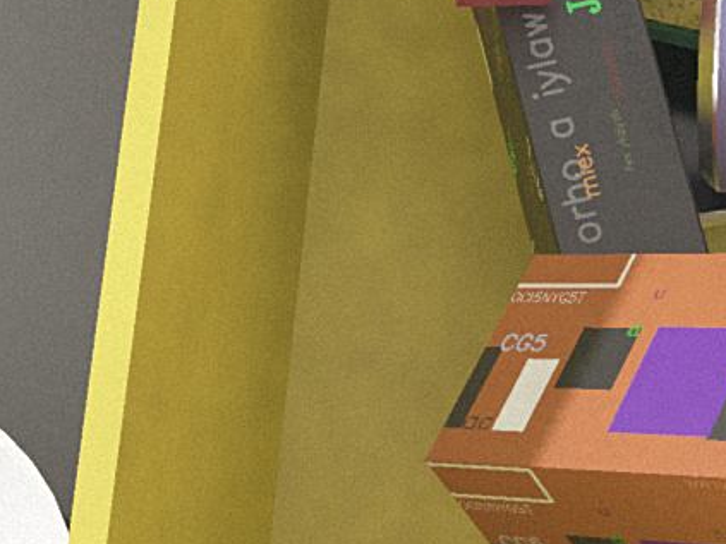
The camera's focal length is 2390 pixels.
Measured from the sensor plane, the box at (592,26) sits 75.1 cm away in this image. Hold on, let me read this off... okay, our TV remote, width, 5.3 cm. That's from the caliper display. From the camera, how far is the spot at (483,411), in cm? roughly 66.3 cm
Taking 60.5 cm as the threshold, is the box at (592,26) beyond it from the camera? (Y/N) Y
